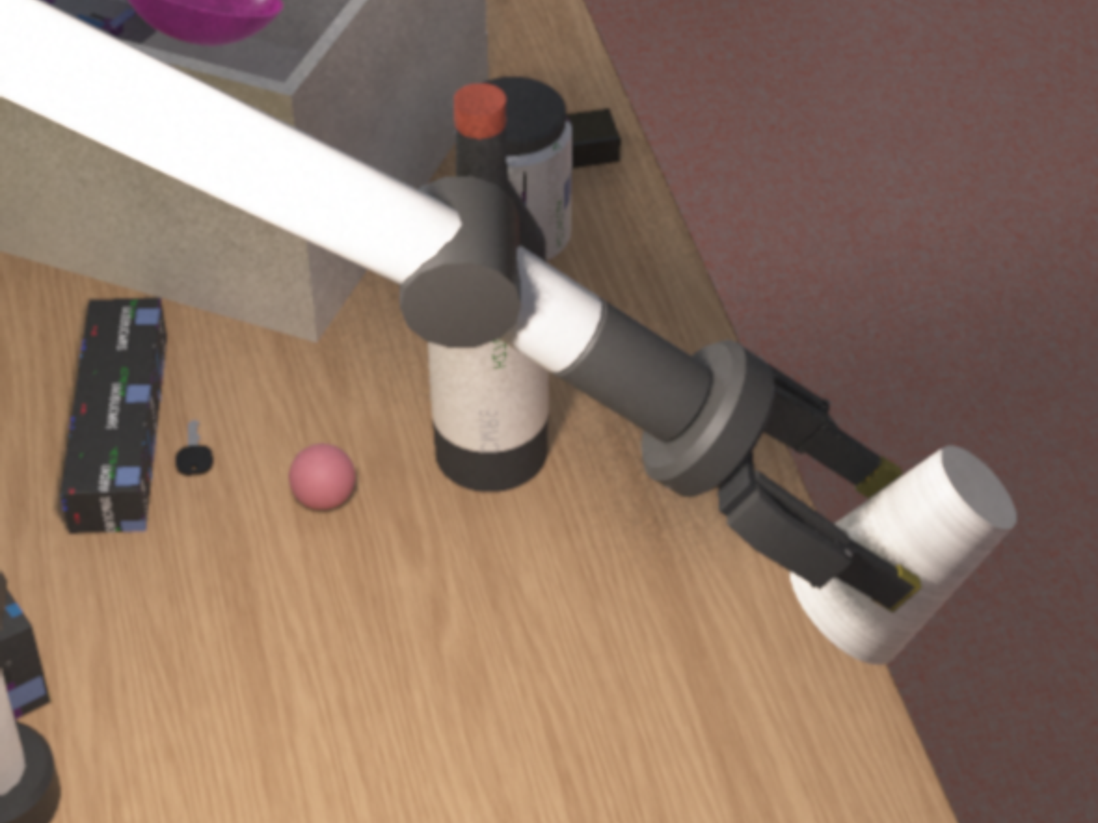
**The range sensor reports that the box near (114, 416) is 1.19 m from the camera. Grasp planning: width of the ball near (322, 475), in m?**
0.03 m wide.

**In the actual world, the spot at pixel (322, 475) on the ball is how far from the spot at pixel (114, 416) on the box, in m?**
I get 0.11 m.

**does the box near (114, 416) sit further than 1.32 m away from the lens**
No

